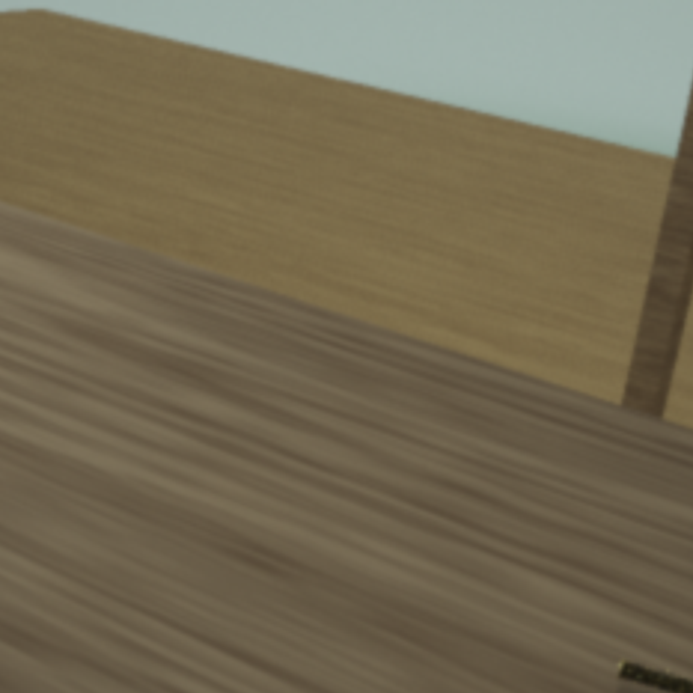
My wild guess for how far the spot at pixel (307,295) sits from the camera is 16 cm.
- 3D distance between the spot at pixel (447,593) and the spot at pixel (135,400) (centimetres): 15
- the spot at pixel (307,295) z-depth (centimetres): 289
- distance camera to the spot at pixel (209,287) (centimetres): 56
